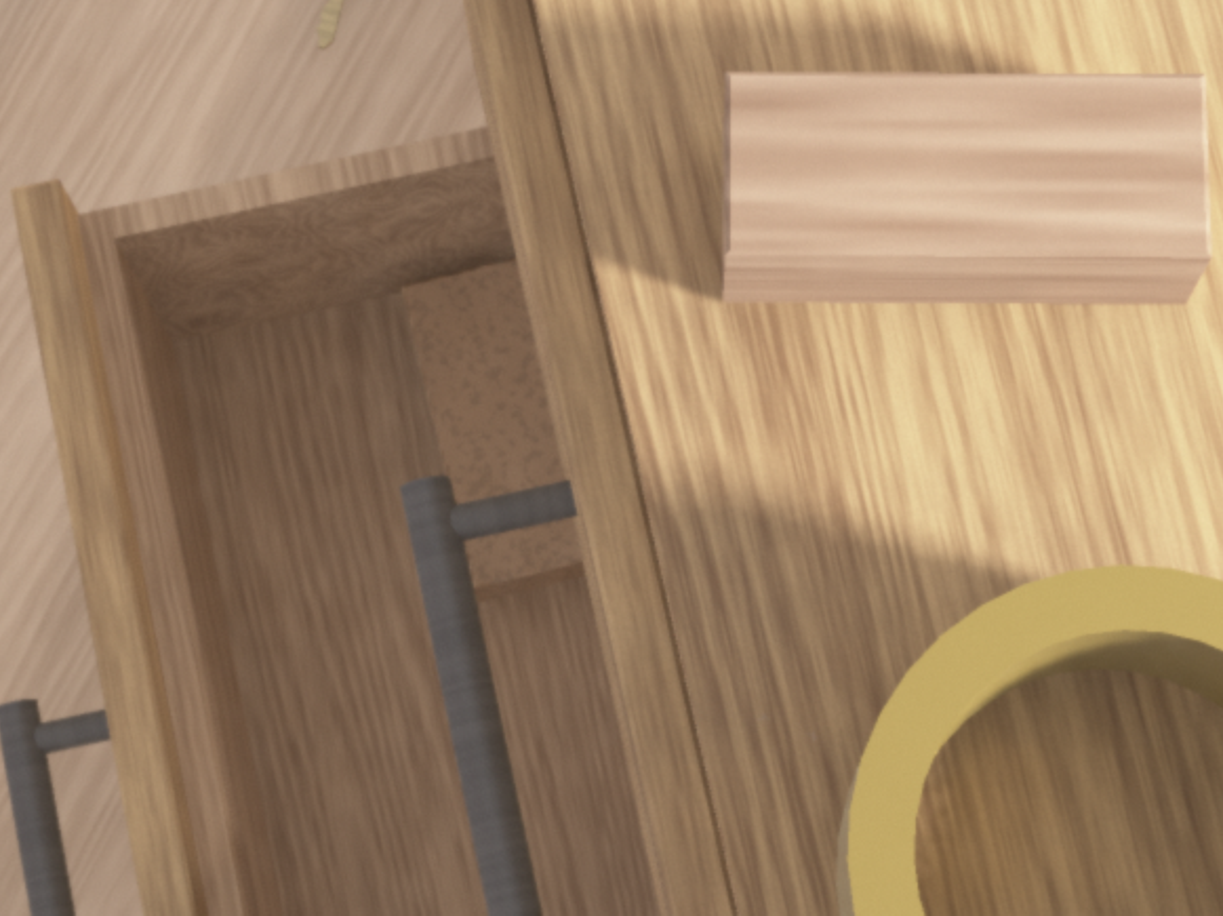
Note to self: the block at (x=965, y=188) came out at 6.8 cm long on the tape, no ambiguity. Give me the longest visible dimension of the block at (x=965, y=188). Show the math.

Real size ≈ 6.8 cm (given)
Answer: 6.8 cm
